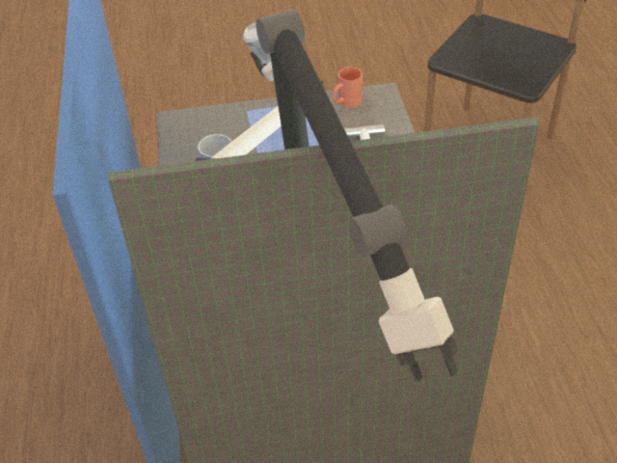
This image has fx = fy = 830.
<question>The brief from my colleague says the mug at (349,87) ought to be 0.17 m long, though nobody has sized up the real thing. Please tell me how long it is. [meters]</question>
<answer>~0.11 m.</answer>
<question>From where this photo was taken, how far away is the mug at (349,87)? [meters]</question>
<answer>~2.27 m.</answer>
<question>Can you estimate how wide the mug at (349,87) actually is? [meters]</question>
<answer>~0.07 m.</answer>
